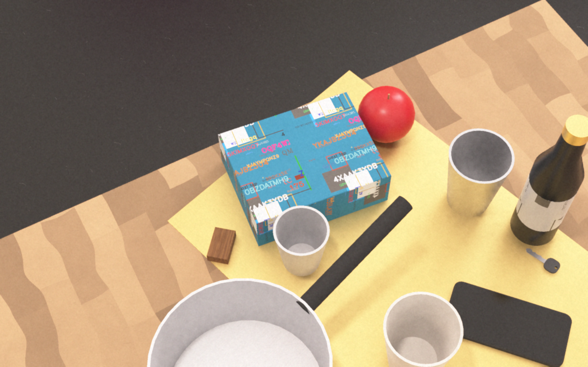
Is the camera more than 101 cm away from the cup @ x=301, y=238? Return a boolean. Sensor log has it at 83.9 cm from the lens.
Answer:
false
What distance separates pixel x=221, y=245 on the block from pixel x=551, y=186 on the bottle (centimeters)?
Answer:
30.2
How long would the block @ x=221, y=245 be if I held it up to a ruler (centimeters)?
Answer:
3.4
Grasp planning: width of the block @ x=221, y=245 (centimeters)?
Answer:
2.1
